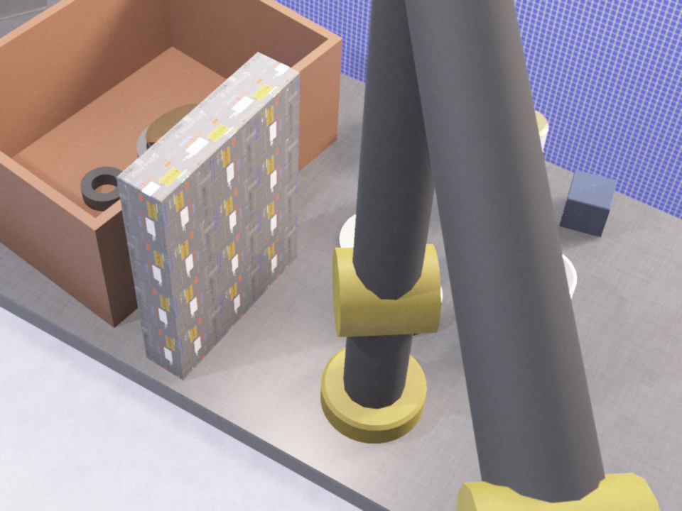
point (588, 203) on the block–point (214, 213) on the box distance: 0.489 m
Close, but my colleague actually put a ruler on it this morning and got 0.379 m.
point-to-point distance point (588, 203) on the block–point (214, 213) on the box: 0.379 m
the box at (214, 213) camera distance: 0.853 m
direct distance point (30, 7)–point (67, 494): 0.749 m
